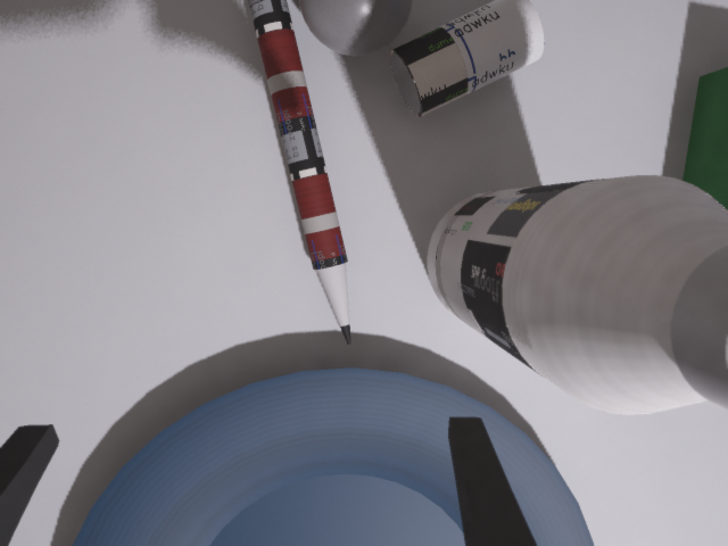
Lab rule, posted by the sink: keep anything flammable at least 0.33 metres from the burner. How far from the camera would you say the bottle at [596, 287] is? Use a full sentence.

Seen from the camera, the bottle at [596, 287] lies at a depth of 0.113 metres.

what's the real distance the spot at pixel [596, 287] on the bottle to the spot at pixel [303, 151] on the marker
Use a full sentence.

Measured point to point, the spot at pixel [596, 287] on the bottle and the spot at pixel [303, 151] on the marker are 0.126 metres apart.

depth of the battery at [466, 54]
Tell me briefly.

The camera depth at the battery at [466, 54] is 0.199 metres.

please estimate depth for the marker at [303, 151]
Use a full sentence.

The marker at [303, 151] has a depth from the camera of 0.209 metres.

